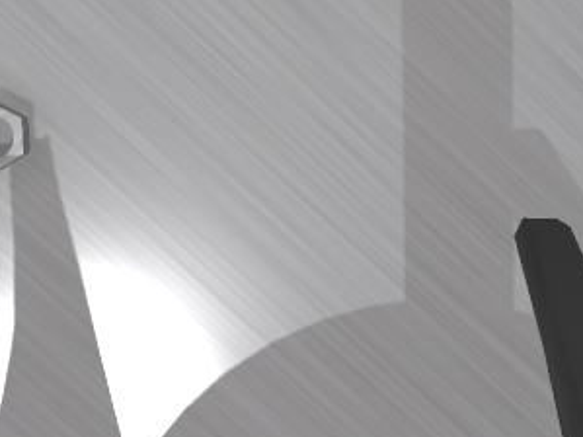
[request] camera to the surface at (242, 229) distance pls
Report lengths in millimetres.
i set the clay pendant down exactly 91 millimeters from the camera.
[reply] 134
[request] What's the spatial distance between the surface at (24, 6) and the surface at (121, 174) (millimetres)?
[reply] 31
